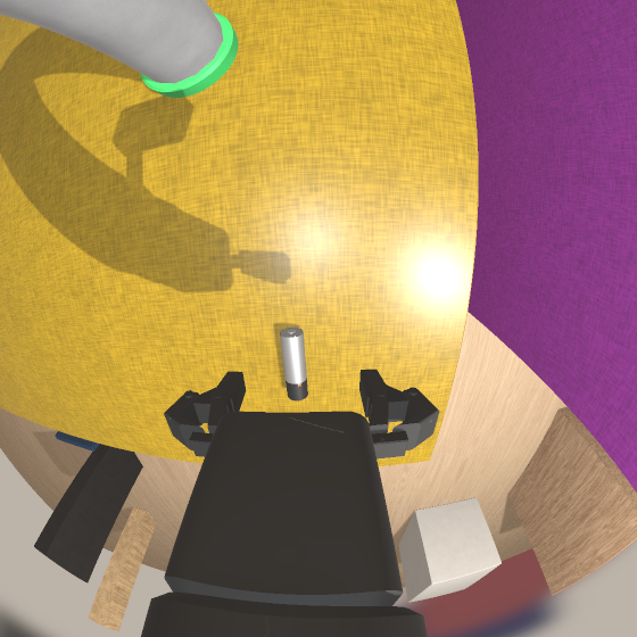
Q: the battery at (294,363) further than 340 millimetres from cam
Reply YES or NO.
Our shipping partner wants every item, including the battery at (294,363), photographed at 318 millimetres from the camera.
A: NO
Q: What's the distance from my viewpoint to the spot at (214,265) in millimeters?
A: 236 millimetres
